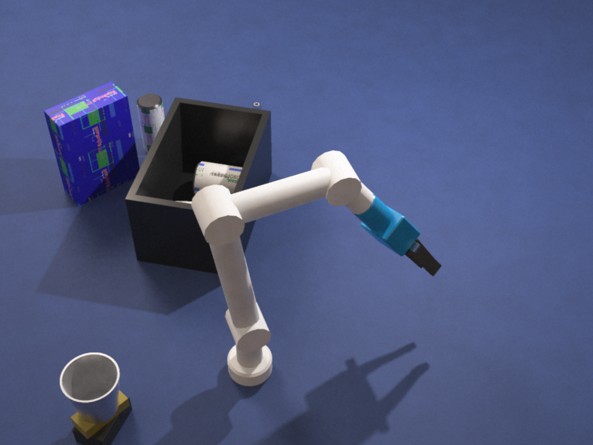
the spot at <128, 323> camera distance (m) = 1.59
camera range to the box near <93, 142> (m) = 1.72
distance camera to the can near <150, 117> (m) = 1.83
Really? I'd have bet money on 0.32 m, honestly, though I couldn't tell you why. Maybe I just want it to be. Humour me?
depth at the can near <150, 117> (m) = 1.83
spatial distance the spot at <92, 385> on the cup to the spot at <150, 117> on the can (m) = 0.64
